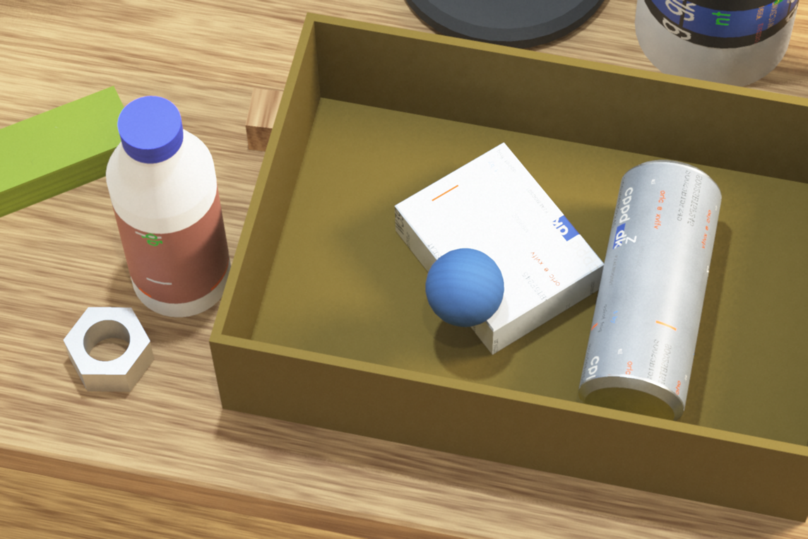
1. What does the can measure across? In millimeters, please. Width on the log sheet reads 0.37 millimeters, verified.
It looks closer to 52 millimeters, so I'd double-check that 0.37 millimeters.
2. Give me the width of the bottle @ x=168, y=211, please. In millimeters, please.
52 millimeters
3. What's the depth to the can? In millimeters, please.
1089 millimeters
